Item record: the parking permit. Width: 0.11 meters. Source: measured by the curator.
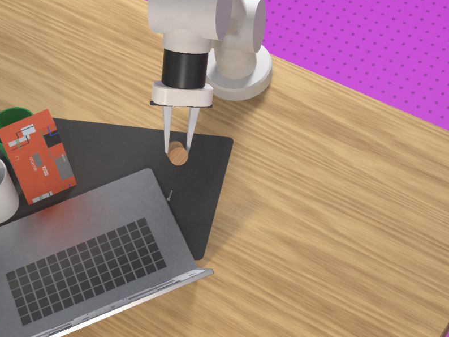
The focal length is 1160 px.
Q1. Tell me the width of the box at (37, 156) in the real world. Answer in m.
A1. Somewhere near 0.09 meters.

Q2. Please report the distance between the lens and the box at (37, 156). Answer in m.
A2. The depth is 2.04 meters.

